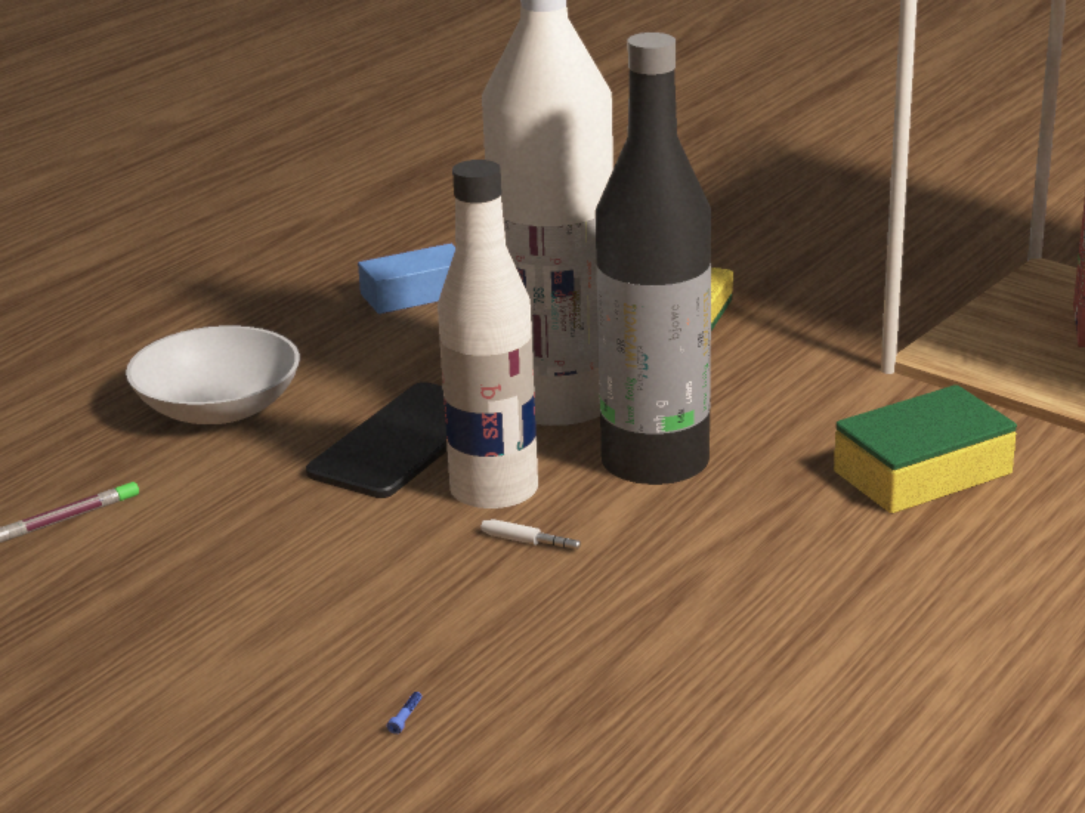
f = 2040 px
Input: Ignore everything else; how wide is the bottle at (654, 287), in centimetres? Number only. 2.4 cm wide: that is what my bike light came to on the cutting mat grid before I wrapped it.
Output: 7.4
